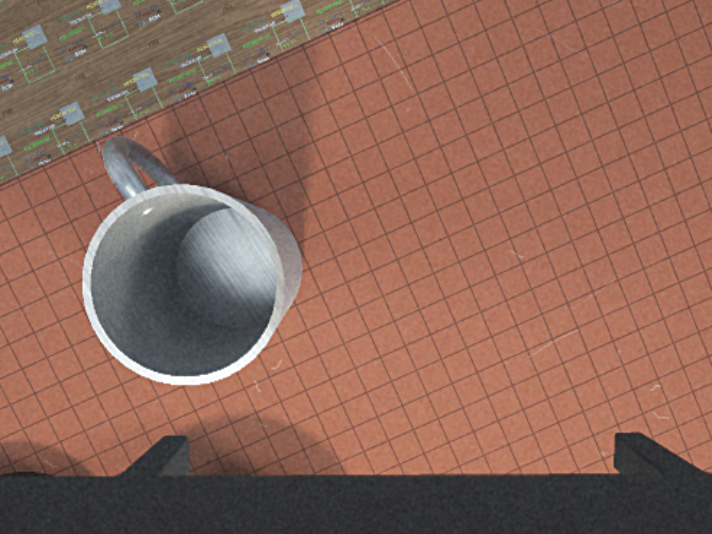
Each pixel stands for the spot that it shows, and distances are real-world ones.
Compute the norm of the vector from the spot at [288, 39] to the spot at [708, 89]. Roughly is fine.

~93 centimeters

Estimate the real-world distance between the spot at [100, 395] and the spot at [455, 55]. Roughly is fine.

~28 centimeters

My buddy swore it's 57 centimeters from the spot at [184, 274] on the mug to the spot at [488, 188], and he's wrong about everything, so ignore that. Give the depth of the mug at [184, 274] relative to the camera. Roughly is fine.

~31 centimeters

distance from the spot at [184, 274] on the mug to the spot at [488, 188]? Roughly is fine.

~18 centimeters

